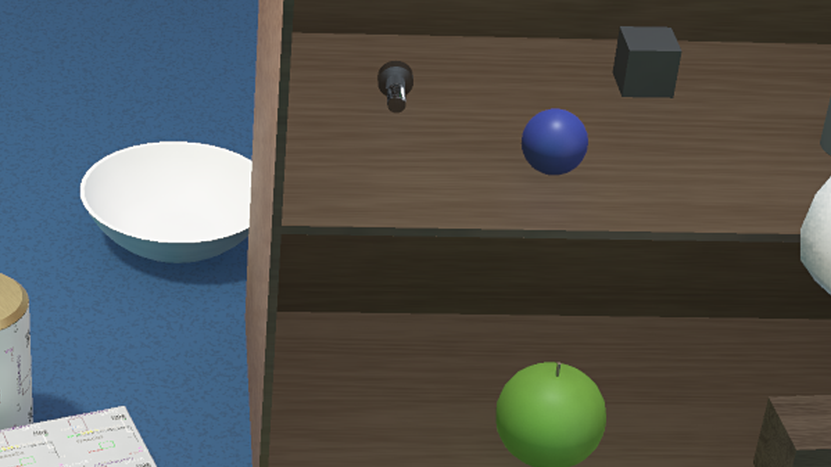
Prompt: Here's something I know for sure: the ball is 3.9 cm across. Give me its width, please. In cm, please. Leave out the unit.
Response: 3.9

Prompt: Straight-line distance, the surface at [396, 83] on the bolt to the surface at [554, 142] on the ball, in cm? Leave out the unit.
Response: 12.8

